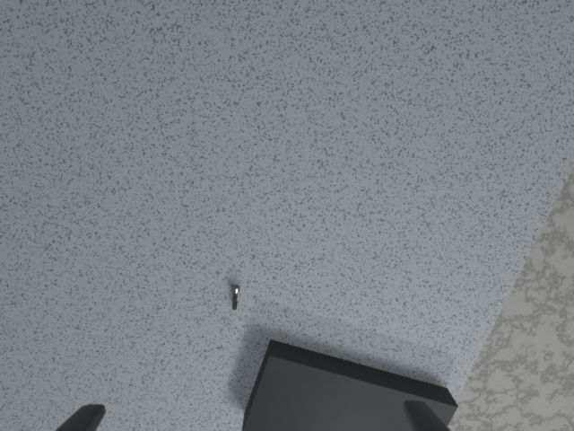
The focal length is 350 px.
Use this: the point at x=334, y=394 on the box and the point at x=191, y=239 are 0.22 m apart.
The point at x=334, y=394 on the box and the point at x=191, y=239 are 0.22 m apart.
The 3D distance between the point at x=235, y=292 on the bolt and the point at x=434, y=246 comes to 0.207 m.
